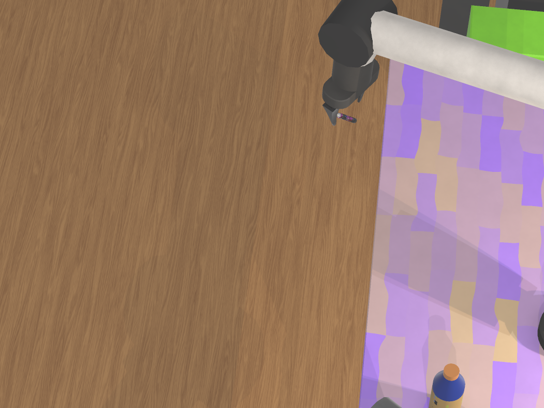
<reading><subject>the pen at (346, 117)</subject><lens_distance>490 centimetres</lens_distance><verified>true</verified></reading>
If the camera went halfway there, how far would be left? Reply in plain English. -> That comes to 245 centimetres.
